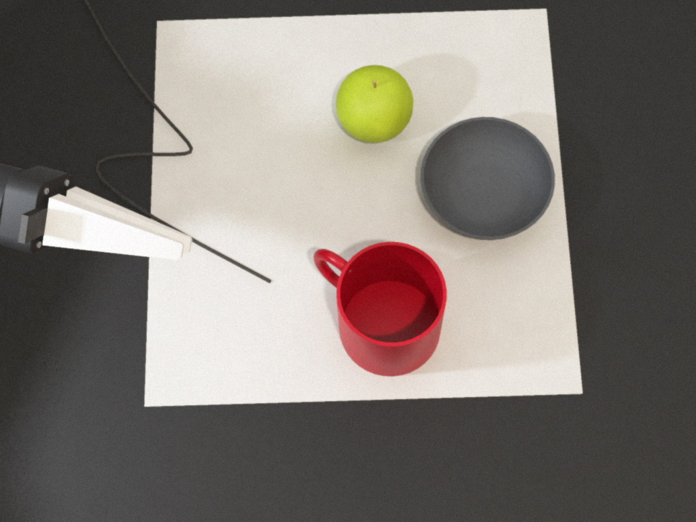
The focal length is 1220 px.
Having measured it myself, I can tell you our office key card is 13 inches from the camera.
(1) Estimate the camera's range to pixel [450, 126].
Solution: The depth is 44 inches.
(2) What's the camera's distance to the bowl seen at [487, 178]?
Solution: I'd estimate 44.5 inches.
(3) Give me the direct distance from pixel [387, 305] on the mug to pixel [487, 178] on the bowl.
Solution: They're about 6.1 inches apart.
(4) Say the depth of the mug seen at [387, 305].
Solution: About 42.9 inches from the camera.
